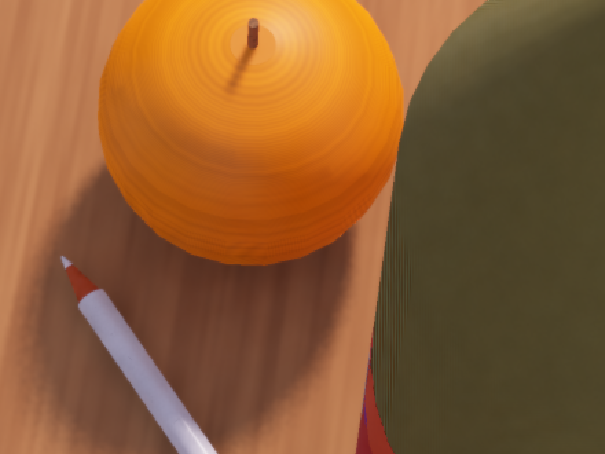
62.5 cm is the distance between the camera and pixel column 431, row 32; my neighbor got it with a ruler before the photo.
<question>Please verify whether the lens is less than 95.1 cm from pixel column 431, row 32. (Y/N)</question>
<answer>Y</answer>
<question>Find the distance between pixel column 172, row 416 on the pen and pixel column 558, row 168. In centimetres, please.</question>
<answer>about 22.8 cm</answer>
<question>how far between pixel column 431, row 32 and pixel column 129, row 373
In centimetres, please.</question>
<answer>about 10.4 cm</answer>
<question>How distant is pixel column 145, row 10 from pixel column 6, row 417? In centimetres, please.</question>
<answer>about 8.7 cm</answer>
